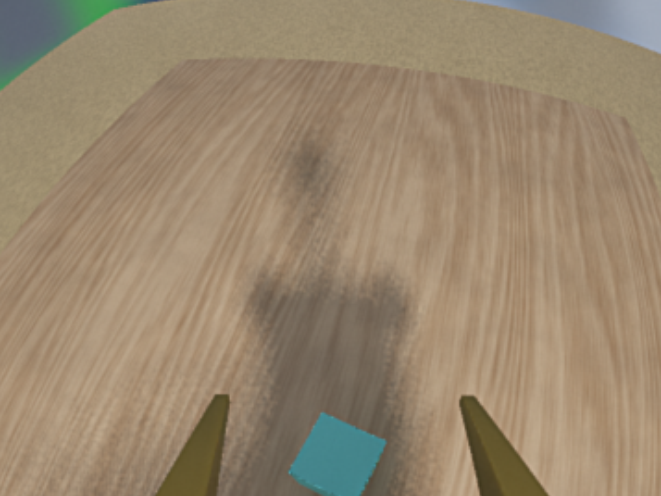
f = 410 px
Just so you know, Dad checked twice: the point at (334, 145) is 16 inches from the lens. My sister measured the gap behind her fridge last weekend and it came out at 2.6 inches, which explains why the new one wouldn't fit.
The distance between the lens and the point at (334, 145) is 16 inches.
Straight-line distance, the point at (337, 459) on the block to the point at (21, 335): 11.4 inches.
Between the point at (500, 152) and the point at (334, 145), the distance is 6.8 inches.
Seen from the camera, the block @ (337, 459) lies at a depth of 7 inches.
